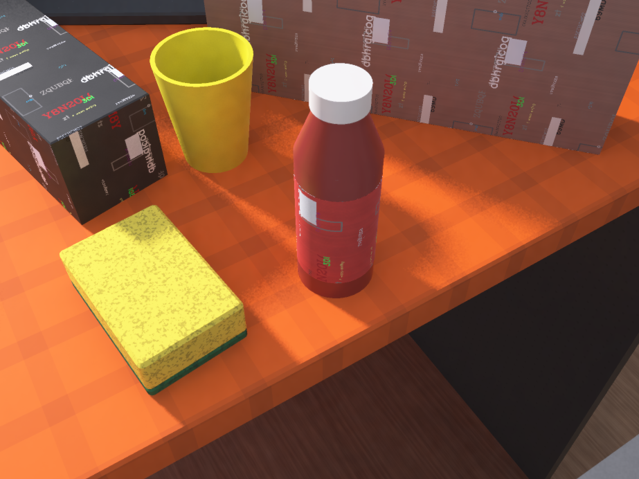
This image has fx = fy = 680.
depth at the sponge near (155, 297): 37 cm
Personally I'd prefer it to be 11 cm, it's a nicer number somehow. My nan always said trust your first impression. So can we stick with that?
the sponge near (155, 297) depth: 37 cm
